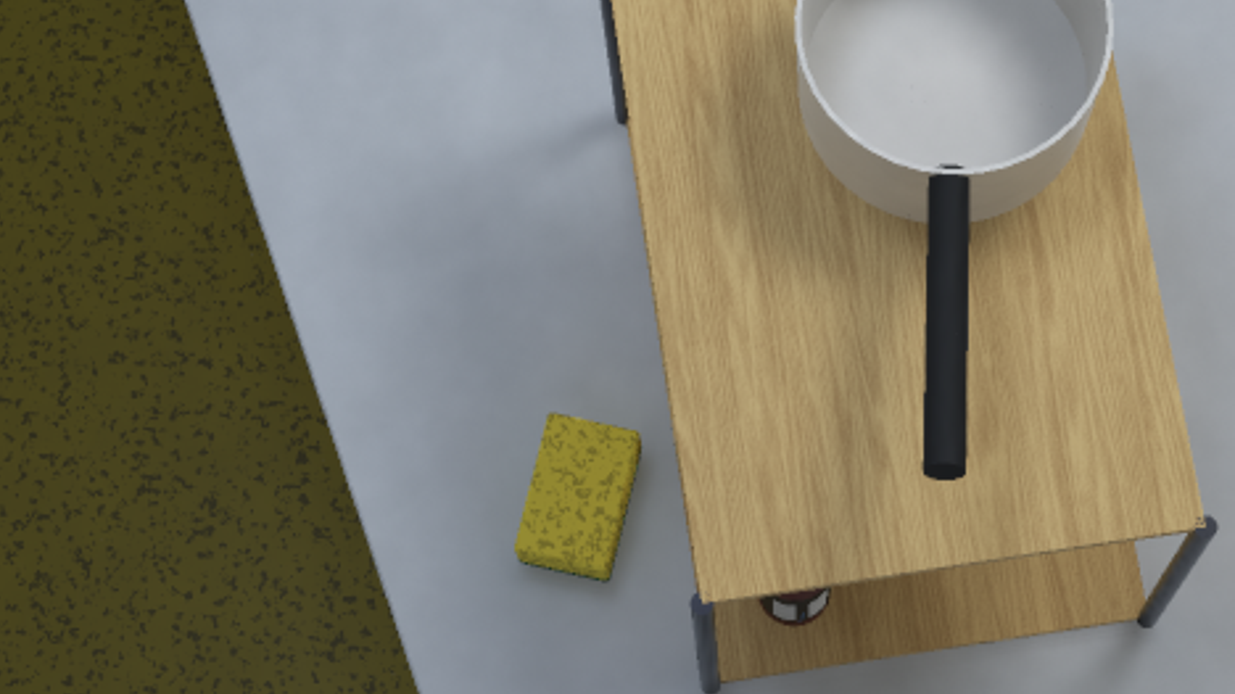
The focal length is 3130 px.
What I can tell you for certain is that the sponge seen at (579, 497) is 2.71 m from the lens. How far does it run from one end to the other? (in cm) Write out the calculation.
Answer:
Distance = 271.0 cm (given)
Edges: (559, 572), (596, 423)
Size in the image = sqrt((596 - 559)^2 + (572 - 423)^2) = 154 px
Physical size = distance * size in the image / focal length = 271.0 * 154 / 3130 = 13.3 cm
